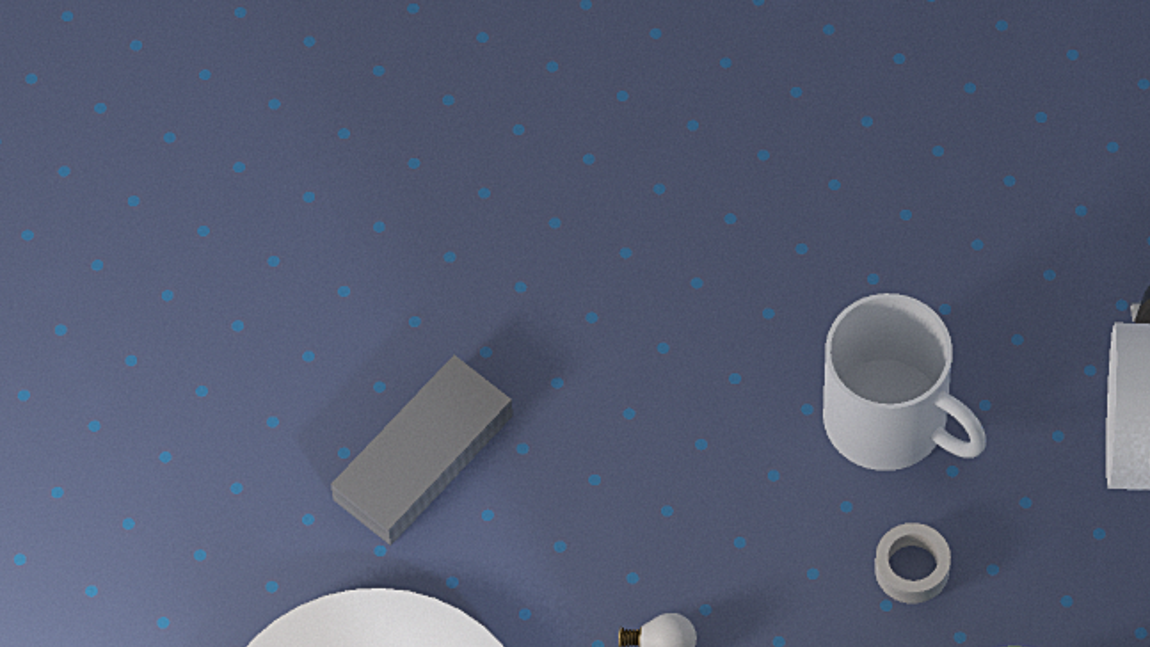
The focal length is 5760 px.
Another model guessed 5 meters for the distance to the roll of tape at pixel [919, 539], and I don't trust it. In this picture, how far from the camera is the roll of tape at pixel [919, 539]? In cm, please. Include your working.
Actual size ≈ 4.6 cm
Endpoints: (877, 562), (950, 562)
Size in the image = 950 - 877 = 73 px
Depth = focal length × actual size / size in the image = 5760 × 4.6 / 73 = 363.0 cm
